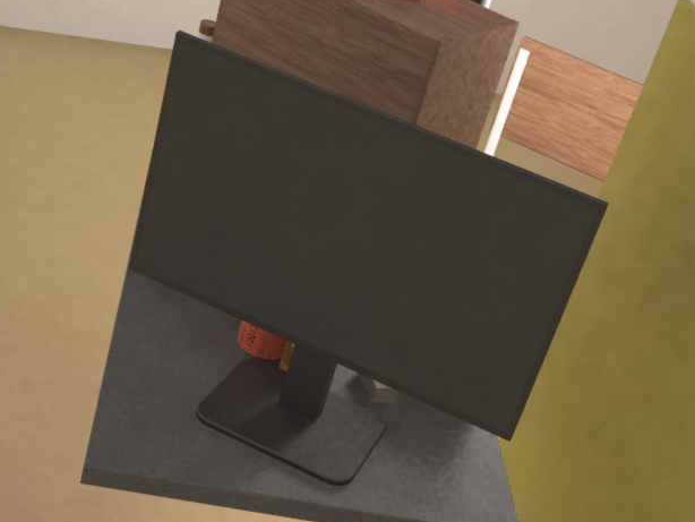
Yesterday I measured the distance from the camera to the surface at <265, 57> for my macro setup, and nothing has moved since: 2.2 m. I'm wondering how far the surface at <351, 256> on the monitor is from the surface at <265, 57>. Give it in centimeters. Straight line: 54 centimeters.
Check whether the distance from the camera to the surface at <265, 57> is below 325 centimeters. yes
